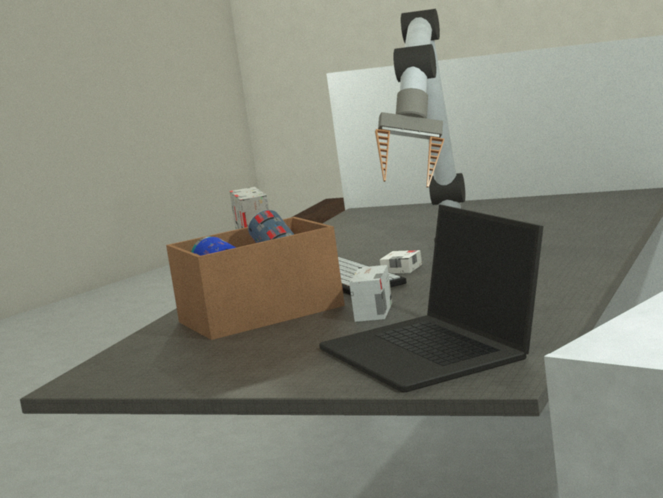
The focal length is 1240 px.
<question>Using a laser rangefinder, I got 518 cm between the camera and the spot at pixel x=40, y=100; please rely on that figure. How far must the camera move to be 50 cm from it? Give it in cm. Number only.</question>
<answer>468</answer>
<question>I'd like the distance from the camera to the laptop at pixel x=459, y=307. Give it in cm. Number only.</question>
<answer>197</answer>
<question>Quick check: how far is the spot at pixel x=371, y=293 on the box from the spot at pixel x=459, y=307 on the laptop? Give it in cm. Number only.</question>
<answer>20</answer>
